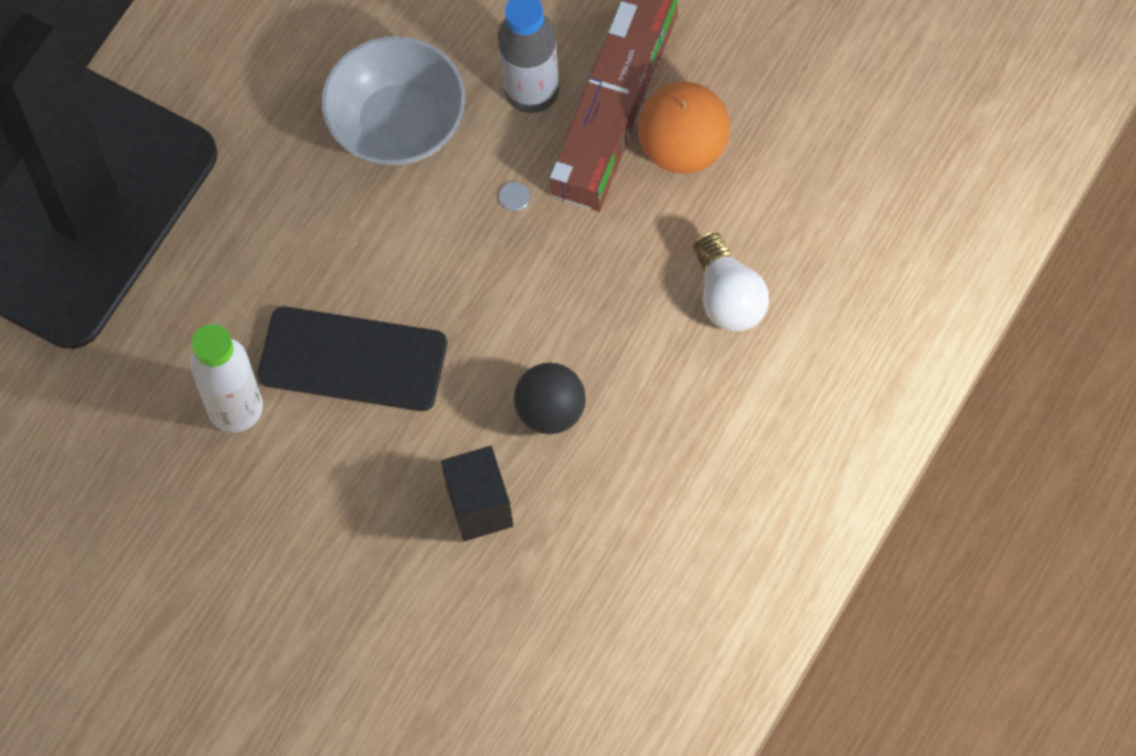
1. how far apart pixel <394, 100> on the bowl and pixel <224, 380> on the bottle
about 0.32 m
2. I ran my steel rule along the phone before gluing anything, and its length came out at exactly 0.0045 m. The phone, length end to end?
About 0.14 m, going by the photo. Is 0.0045 m a typo?
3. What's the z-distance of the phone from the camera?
about 2.49 m
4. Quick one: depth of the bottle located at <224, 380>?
about 2.39 m
